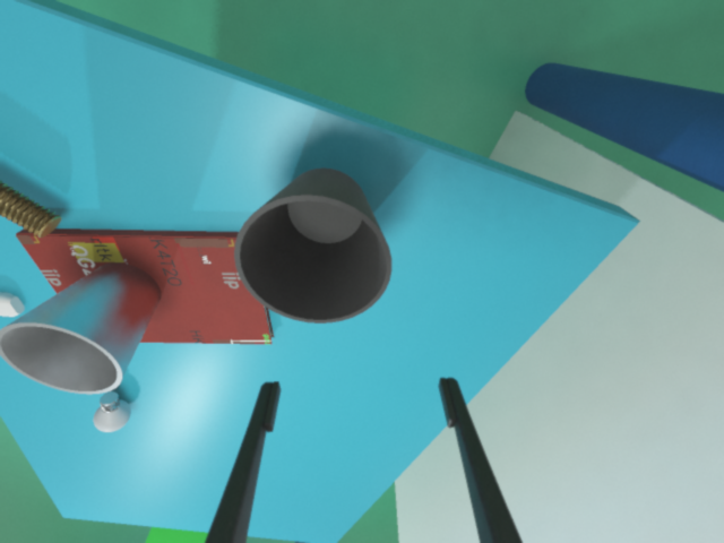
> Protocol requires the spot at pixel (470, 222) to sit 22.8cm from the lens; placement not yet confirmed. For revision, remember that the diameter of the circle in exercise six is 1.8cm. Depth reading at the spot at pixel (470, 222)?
24.9cm
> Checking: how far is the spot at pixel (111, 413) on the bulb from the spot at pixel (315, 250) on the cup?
32.3cm
